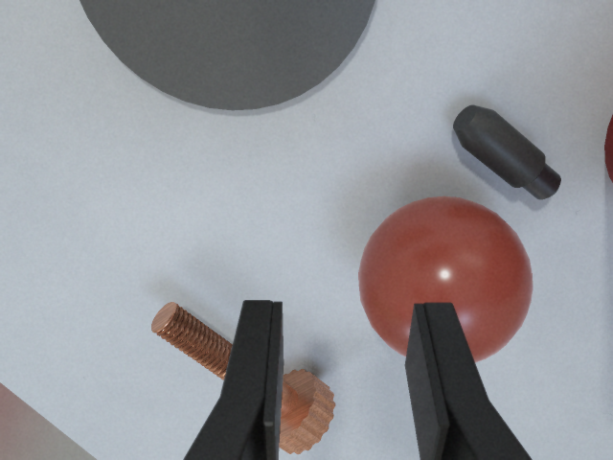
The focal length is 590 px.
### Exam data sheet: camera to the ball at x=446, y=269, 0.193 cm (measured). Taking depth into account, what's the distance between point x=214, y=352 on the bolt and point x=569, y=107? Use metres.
roughly 0.175 m

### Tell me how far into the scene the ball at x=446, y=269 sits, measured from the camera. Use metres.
That 0.193 cm doesn't fit this picture. I'd estimate 0.193 m.

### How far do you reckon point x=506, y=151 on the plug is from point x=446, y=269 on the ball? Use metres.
roughly 0.049 m

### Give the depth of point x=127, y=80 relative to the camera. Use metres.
roughly 0.21 m

